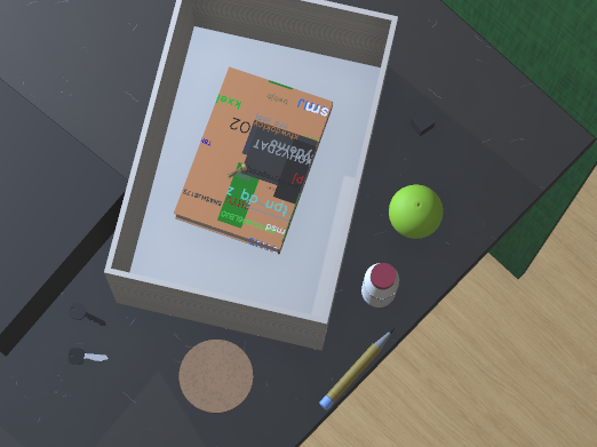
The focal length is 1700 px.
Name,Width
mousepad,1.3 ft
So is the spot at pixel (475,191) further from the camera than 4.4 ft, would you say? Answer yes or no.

yes

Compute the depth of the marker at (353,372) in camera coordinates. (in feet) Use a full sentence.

The depth at the marker at (353,372) is 6.8 ft.

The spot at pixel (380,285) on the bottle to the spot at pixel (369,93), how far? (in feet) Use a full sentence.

Taking depth into account, the spot at pixel (380,285) on the bottle and the spot at pixel (369,93) are 0.9 ft apart.

